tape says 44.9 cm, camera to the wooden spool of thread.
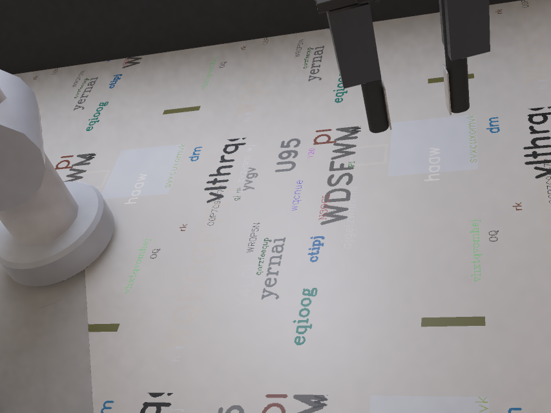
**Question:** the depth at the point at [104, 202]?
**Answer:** 73.2 cm

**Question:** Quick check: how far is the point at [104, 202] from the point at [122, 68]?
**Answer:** 31 cm

